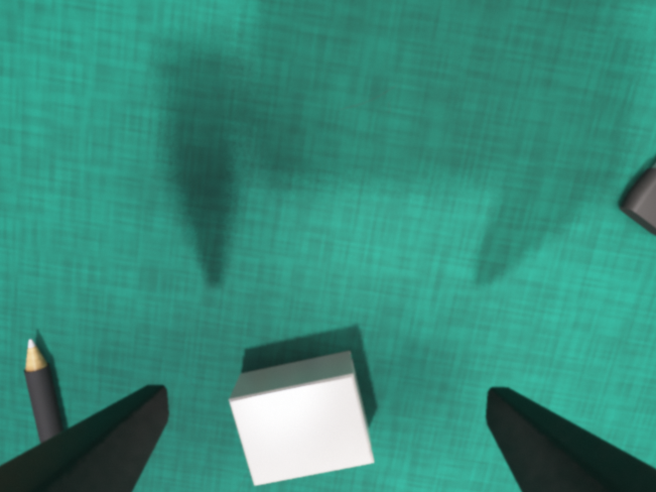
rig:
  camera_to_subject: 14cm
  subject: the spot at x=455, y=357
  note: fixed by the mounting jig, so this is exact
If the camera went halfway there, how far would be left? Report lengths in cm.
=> 7cm
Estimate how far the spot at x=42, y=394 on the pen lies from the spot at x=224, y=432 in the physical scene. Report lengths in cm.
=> 7cm
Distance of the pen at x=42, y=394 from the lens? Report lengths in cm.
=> 14cm
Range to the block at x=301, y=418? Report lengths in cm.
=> 12cm
